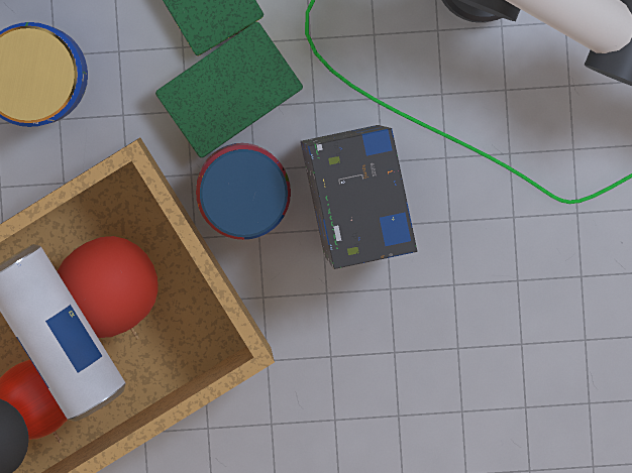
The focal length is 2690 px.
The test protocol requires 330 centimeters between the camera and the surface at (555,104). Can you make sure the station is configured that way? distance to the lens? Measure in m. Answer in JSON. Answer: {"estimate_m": 2.18}
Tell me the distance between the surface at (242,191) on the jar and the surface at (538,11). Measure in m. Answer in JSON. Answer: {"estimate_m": 0.28}
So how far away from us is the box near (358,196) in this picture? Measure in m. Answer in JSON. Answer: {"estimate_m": 2.01}
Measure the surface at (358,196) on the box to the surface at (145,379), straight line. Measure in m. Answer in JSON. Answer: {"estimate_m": 0.28}
